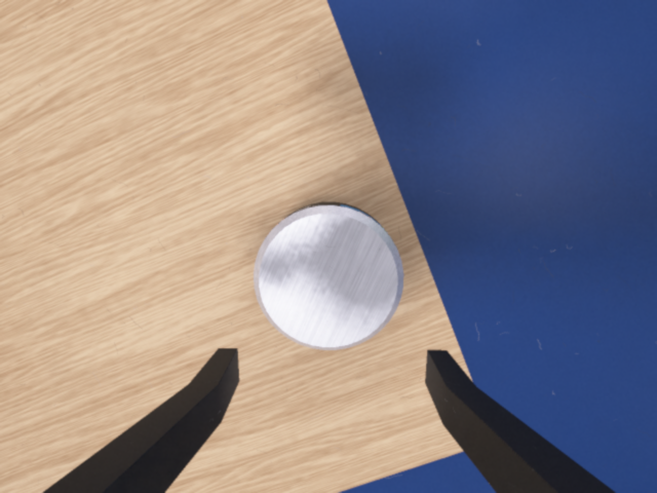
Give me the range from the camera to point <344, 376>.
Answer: 24.7 cm.
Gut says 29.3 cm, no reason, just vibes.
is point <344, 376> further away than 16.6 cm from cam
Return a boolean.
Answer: True
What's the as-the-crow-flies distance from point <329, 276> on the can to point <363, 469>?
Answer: 16.3 cm.
